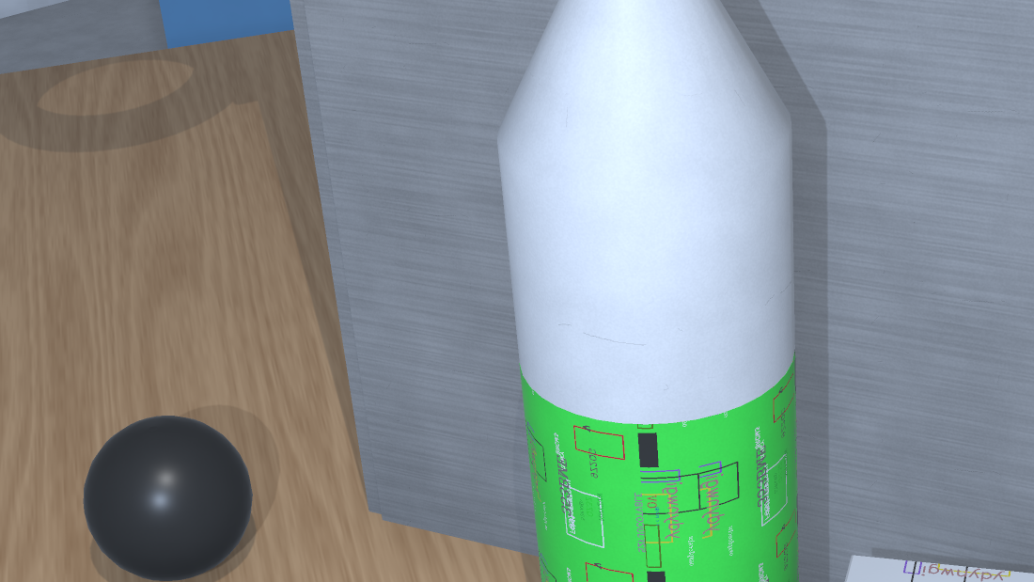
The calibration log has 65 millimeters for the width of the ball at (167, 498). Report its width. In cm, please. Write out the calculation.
Physical size ≈ 6.5 cm (given)
So the width is 6.5 cm.
